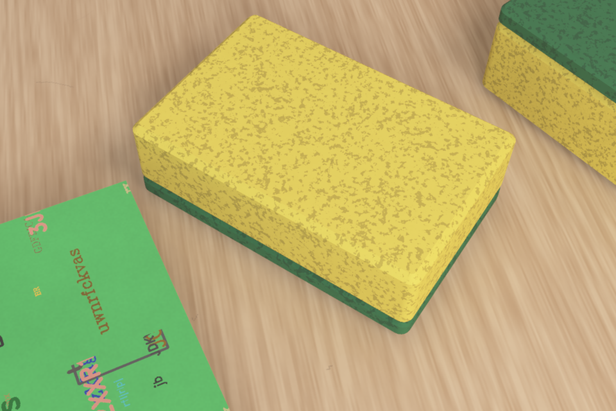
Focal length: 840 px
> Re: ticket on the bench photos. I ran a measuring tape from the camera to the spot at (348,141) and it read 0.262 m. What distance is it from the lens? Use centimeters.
26.2 centimetres
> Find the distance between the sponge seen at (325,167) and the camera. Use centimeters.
about 25.6 centimetres
